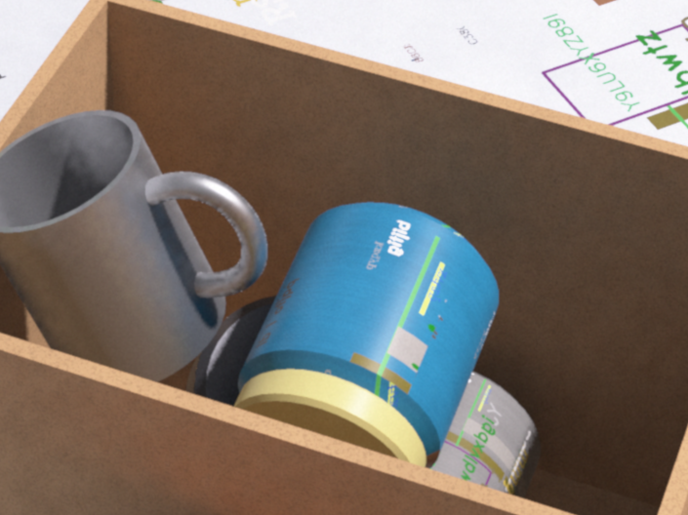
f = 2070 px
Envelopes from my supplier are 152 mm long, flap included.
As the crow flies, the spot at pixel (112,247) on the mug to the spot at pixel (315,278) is 80 mm.
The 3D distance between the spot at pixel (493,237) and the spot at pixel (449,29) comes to 348 mm.
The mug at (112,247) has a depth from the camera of 766 mm.
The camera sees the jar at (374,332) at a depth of 771 mm.
